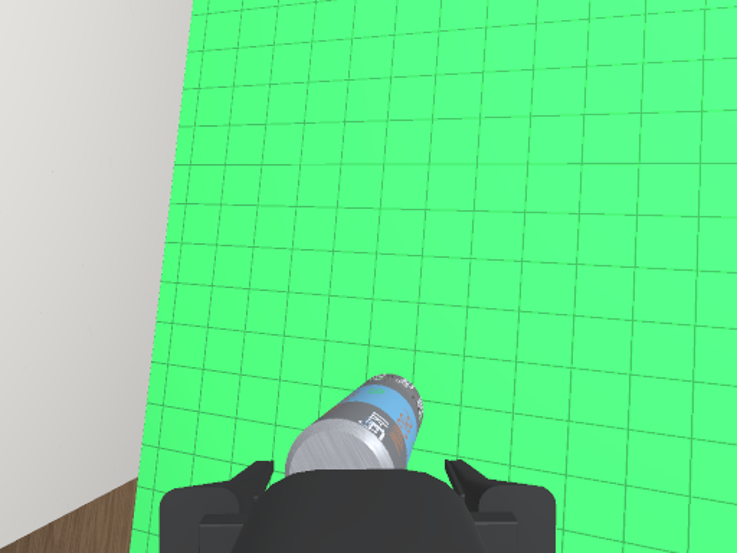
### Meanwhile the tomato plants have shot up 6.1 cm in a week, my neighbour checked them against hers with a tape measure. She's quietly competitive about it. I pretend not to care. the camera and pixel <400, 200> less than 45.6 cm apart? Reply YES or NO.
YES.

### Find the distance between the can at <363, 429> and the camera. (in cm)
17.4 cm.

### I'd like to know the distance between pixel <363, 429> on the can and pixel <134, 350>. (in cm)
66.5 cm.

